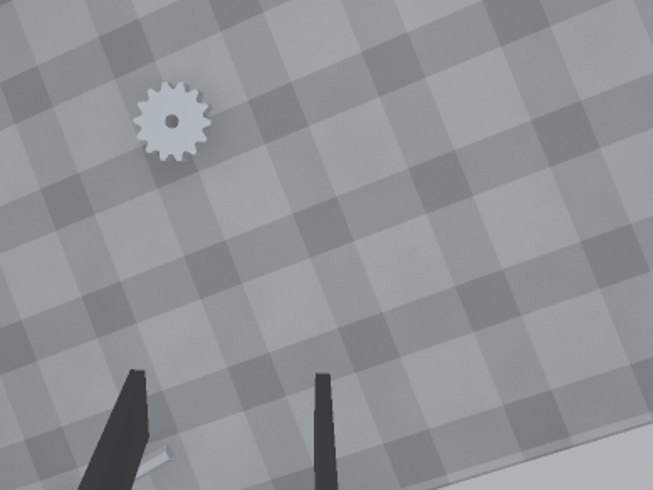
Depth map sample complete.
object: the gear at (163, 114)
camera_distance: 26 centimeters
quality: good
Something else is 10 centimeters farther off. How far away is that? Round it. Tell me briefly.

Going by the figure you gave, it's 36 centimeters.

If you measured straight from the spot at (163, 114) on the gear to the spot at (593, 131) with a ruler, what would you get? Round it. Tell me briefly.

17 centimeters

